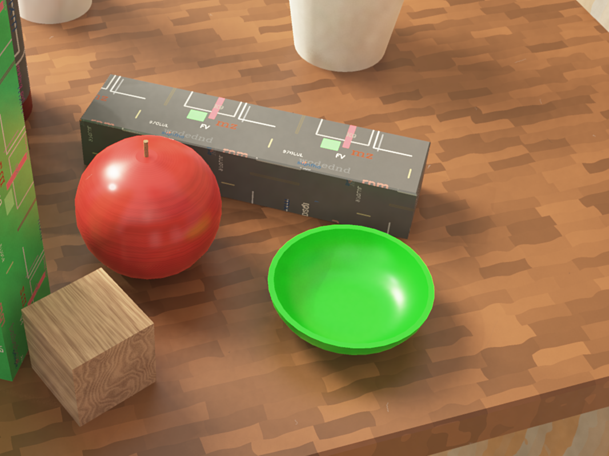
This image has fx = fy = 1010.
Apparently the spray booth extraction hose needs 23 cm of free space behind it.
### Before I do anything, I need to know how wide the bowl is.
Roughly 9 cm.

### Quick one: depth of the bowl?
It's roughly 56 cm from the lens.

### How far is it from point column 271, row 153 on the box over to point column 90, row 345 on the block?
Close to 18 cm.

